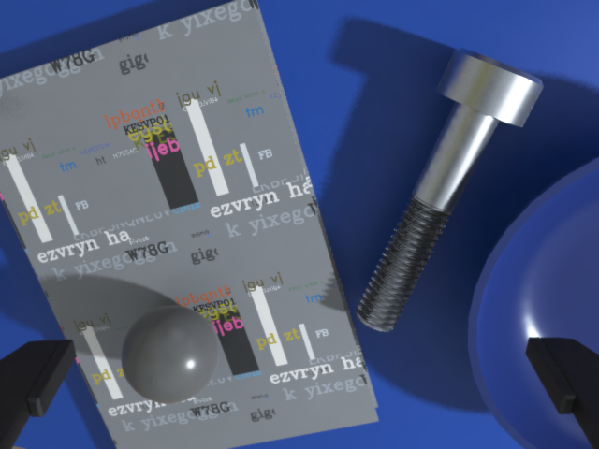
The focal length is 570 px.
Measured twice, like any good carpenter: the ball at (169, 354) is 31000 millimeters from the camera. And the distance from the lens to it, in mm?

31000 millimeters can't be right. It looks like about 199 millimeters.

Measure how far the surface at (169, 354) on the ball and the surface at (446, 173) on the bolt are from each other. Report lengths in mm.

113 millimeters

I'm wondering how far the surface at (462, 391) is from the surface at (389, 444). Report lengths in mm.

41 millimeters

